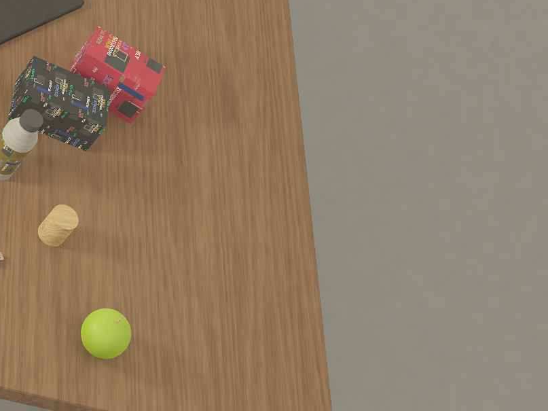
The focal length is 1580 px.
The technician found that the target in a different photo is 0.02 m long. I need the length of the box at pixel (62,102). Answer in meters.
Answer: 0.14
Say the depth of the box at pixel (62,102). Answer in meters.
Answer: 2.26
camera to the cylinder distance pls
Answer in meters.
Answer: 2.15
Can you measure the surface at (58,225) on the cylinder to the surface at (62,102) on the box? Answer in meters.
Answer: 0.2
